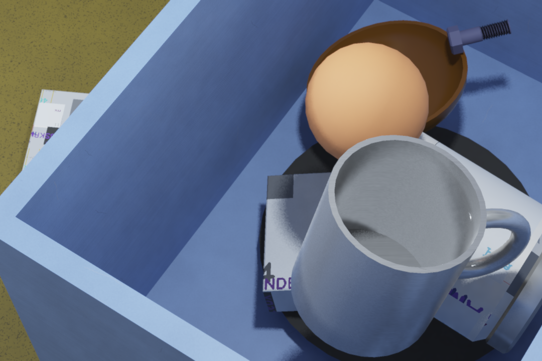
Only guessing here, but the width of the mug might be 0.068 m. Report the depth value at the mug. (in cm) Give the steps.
Actual span ≈ 8.1 cm
Edges: (323, 192), (445, 298)
Span in pixels = √((445 − 323)² + (298 − 192)²) = 162 px
Focal length ≈ 1260 px
Depth = focal length × actual span / span in pixels = 1260 × 8.1 / 162 = 63.0 cm
